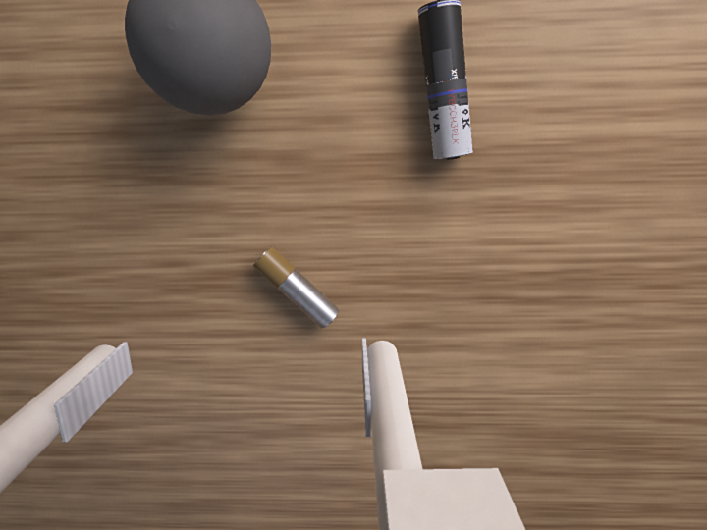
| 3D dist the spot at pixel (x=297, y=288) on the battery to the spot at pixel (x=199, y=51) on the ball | 11 centimetres |
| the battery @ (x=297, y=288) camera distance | 22 centimetres |
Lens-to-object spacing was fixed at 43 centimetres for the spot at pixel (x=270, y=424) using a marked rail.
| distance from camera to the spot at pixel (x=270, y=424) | 43 centimetres |
